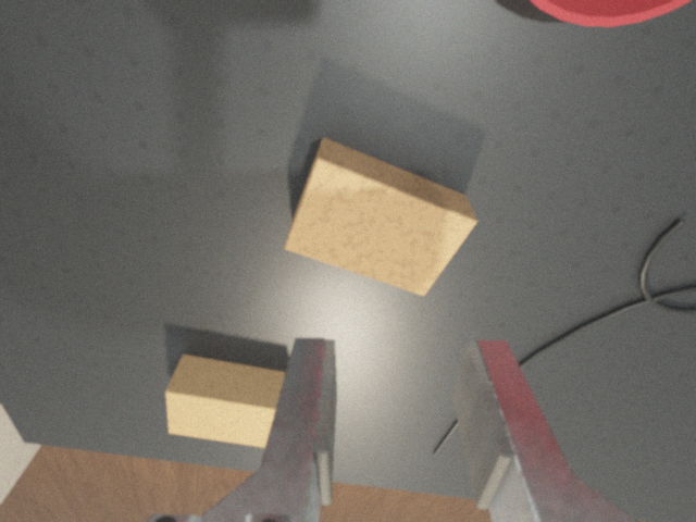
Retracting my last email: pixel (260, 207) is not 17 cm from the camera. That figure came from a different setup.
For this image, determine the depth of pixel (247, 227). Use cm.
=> 24.3 cm
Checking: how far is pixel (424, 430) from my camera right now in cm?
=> 38.1 cm
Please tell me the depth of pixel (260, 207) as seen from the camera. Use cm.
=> 23.4 cm
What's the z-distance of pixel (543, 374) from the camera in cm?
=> 32.3 cm
